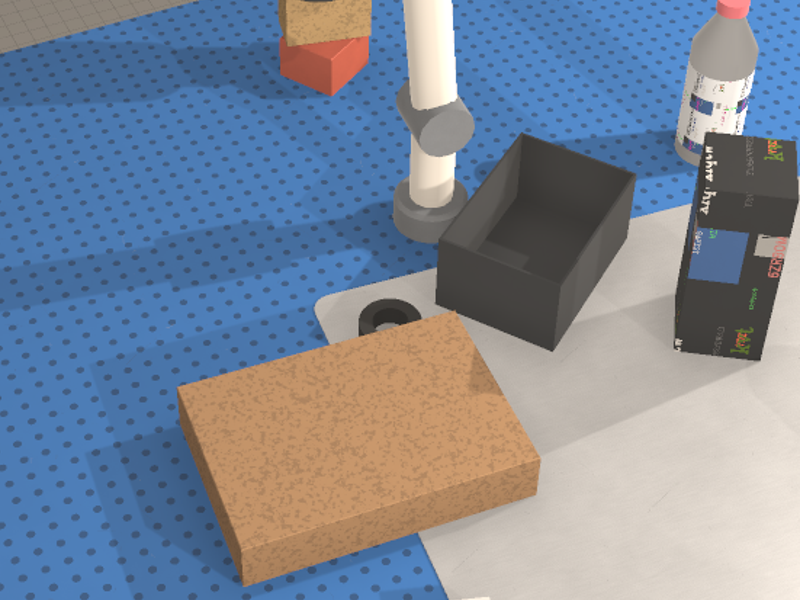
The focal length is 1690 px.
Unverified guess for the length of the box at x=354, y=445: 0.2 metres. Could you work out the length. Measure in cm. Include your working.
Distance ≈ 134.1 cm
Endpoints: (205, 488), (503, 394)
Apparent span = √((503 - 205)² + (488 - 394)²) = 312 px
Real span = distance · apparent span / focal length = 134.1 · 312 / 1690 = 24.8 cm
